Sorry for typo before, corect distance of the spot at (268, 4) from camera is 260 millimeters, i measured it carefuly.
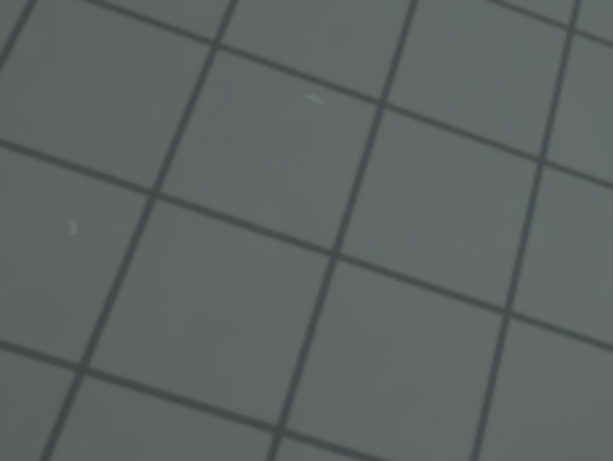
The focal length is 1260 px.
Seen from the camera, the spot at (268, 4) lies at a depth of 260 millimeters.
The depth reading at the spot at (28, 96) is 242 millimeters.
